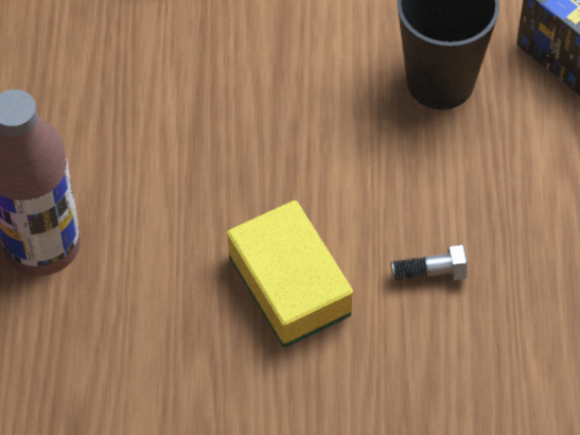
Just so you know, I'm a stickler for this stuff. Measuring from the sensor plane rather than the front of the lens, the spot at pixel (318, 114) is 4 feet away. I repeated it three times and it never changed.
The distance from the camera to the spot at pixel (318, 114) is 4 feet.
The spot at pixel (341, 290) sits 4 feet from the camera.
